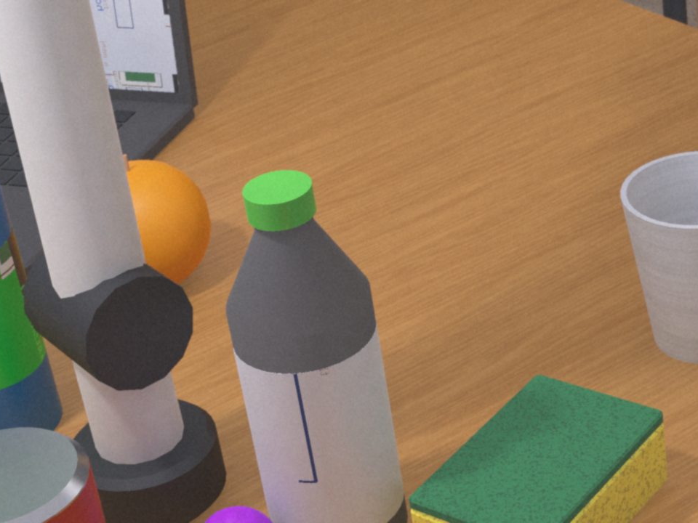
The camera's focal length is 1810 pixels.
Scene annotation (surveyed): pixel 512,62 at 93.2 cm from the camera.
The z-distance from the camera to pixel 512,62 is 93.2 cm.
